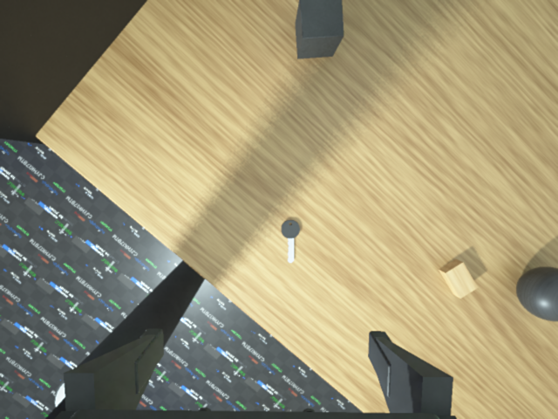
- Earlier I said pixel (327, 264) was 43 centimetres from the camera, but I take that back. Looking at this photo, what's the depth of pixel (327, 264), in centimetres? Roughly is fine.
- It's roughly 41 centimetres from the lens.
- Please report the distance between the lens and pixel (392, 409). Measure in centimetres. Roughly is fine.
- The depth is 13 centimetres.
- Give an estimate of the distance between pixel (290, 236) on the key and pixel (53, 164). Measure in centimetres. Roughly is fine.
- Somewhere around 127 centimetres.
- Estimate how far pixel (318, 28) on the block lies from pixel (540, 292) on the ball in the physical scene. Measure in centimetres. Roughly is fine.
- My estimate is 40 centimetres.
